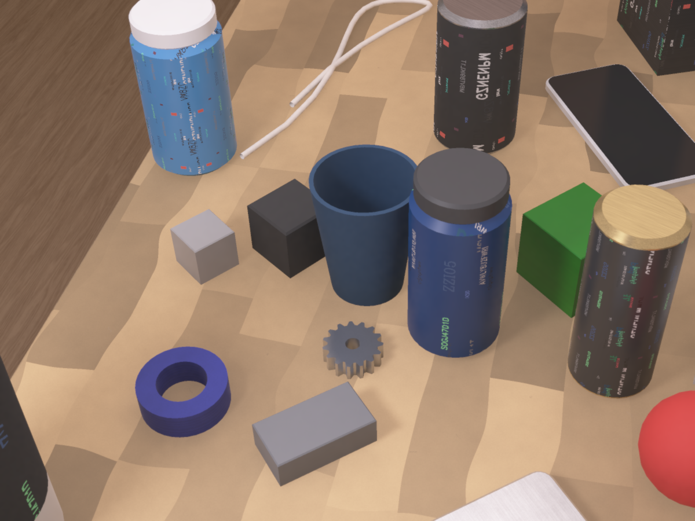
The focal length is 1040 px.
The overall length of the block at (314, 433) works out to 6.8 cm.
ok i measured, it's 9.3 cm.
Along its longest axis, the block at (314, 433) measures 9.3 cm.
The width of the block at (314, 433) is 5.5 cm.
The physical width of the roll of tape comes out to 7.7 cm.
